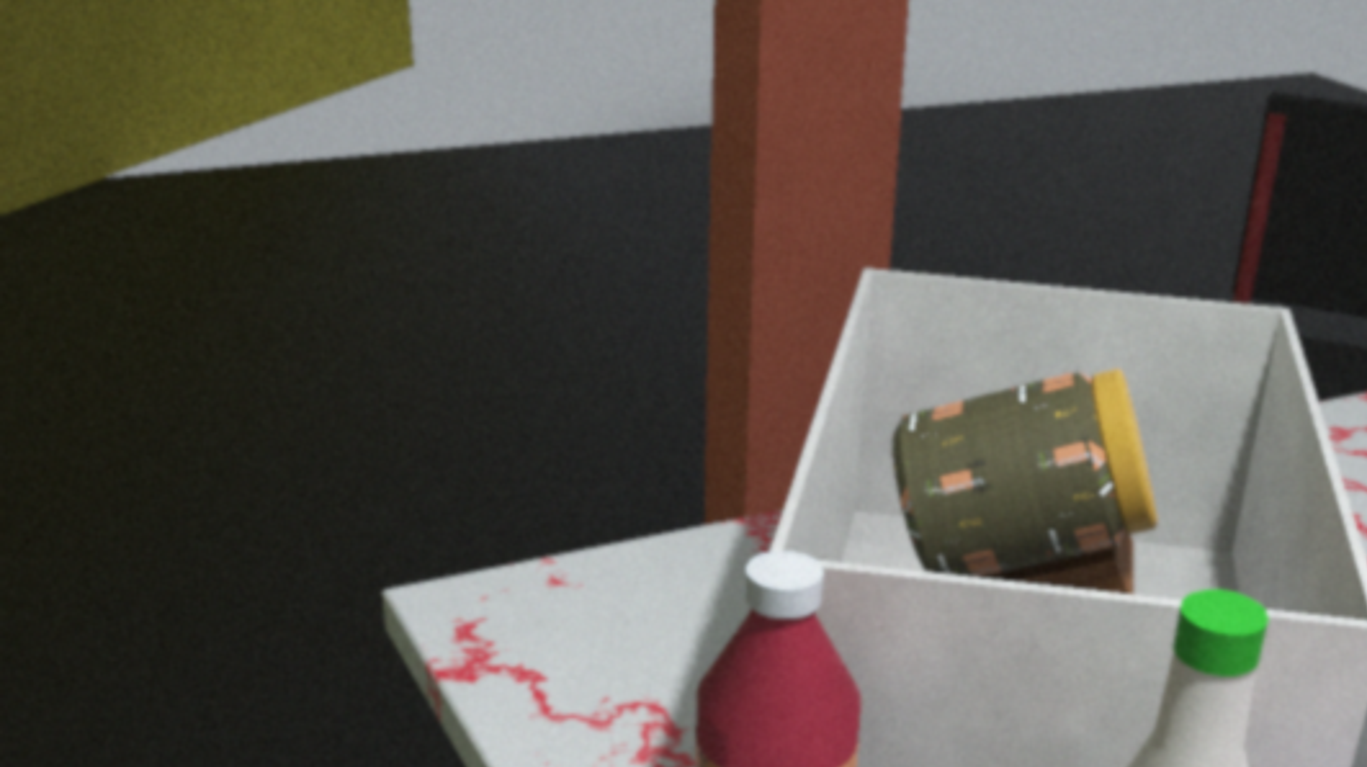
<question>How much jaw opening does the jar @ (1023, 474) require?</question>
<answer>11.2cm</answer>
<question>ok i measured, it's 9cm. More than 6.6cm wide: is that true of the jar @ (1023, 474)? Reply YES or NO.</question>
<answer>YES</answer>
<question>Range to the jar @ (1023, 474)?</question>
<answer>60.9cm</answer>
